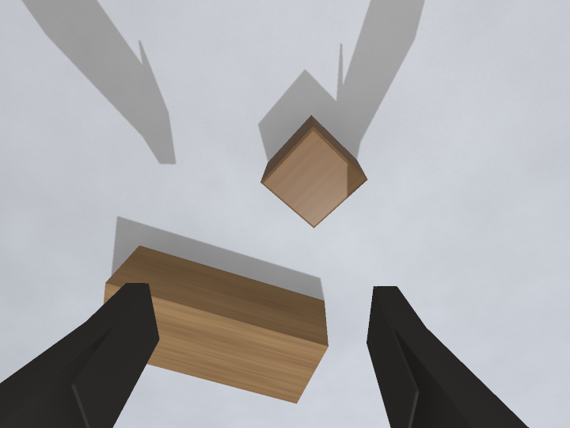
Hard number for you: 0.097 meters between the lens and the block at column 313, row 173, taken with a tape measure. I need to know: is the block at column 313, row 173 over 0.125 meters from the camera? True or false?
False

